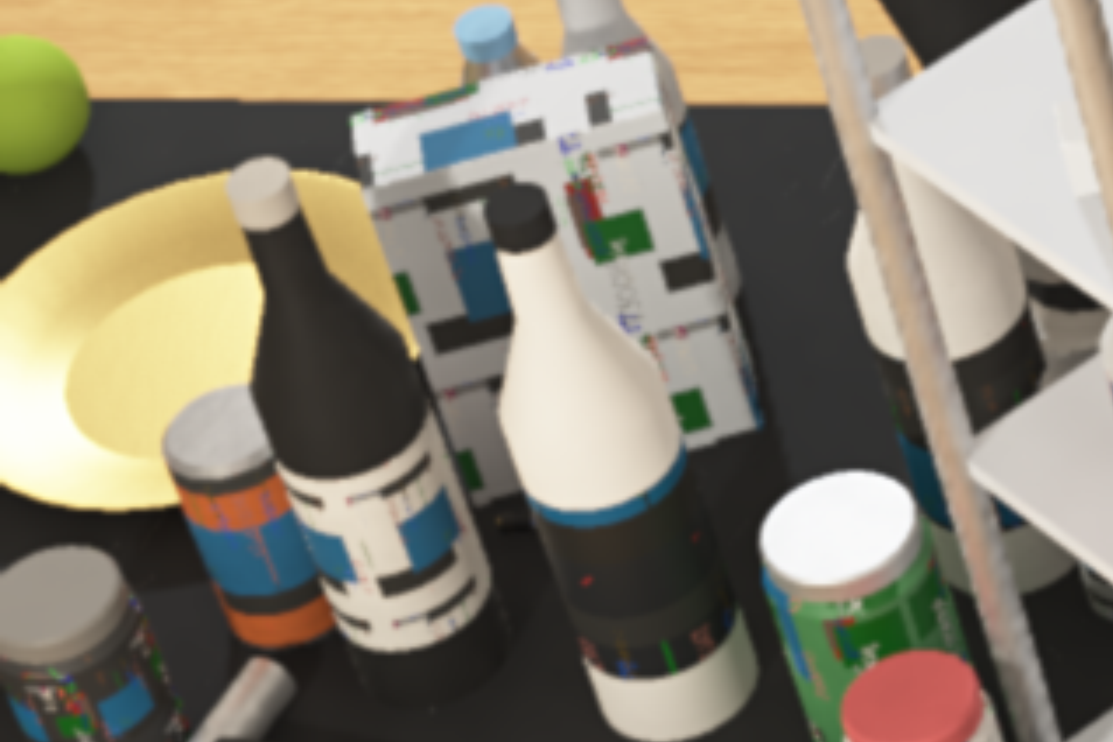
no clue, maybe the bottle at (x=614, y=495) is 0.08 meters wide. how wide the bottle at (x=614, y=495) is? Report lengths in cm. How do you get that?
Depth: about 287.6 cm
Edges: (526, 485), (682, 433)
Span in pixels = sqrt((682 - 526)^2 + (485 - 433)^2) = 164 px
Focal length: about 6330 px
True span = depth * span in pixels / focal length = 287.6 * 164 / 6330 = 7.5 cm
